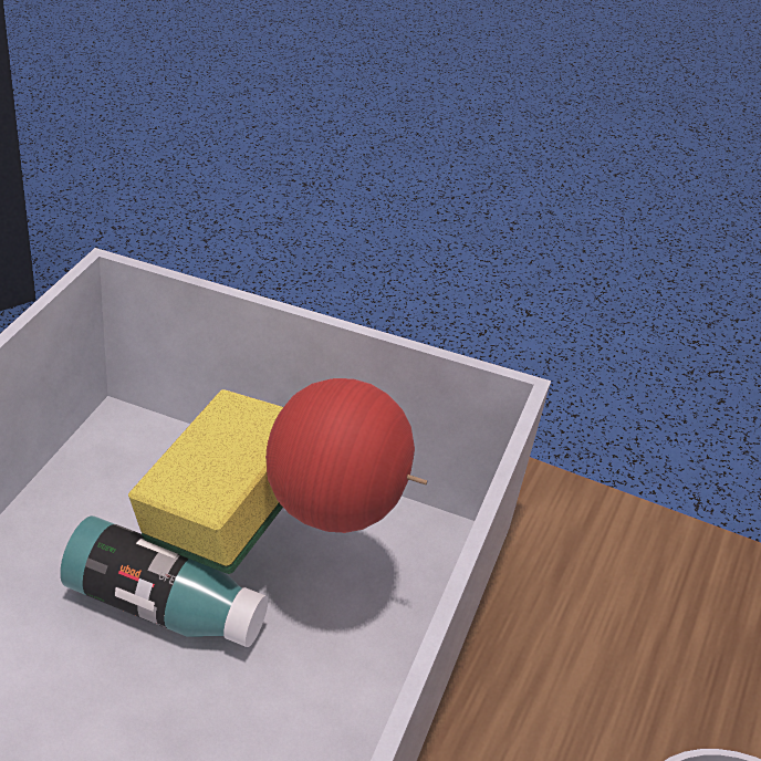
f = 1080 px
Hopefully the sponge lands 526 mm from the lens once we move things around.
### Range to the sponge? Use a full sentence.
The distance from the camera to the sponge is 583 mm.

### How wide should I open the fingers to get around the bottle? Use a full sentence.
Measured across, the bottle comes to 40 mm.

